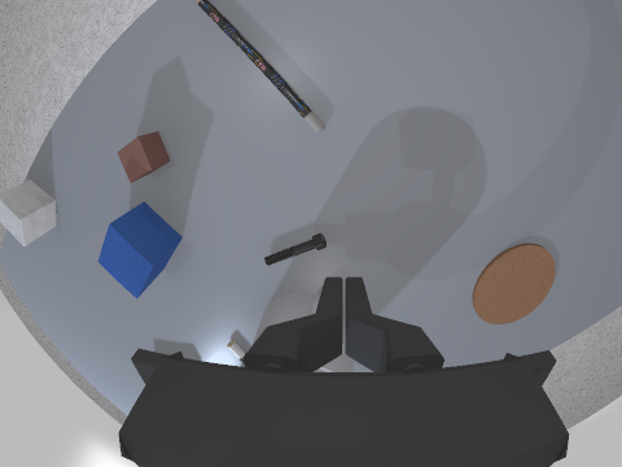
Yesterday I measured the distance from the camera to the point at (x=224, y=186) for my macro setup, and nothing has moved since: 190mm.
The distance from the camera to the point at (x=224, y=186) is 190mm.
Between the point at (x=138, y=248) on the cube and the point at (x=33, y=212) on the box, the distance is 160mm.
